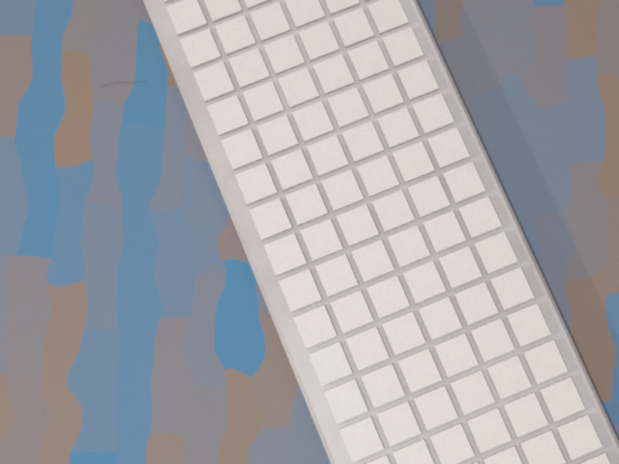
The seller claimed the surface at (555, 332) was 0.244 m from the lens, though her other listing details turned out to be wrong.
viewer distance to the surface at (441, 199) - 0.481 m.
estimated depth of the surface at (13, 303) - 0.488 m.
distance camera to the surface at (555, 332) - 0.473 m.
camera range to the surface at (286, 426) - 0.477 m.
